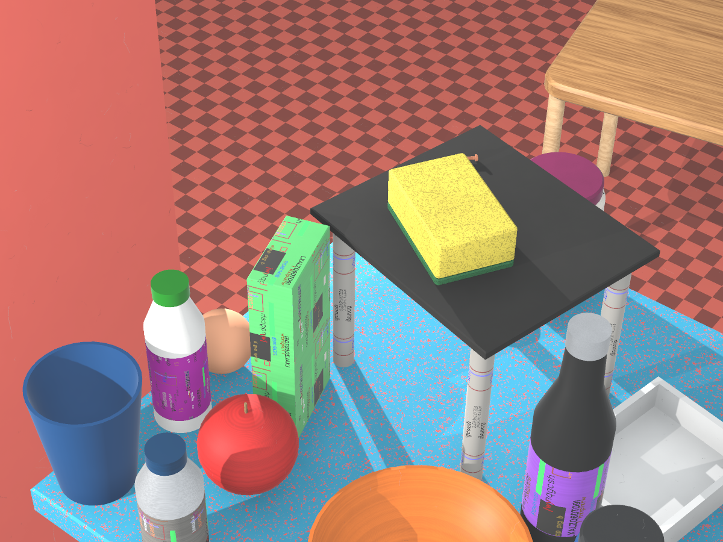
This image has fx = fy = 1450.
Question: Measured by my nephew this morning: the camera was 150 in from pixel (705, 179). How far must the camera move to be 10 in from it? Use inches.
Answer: 140

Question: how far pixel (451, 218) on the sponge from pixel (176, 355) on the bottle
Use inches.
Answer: 12.7

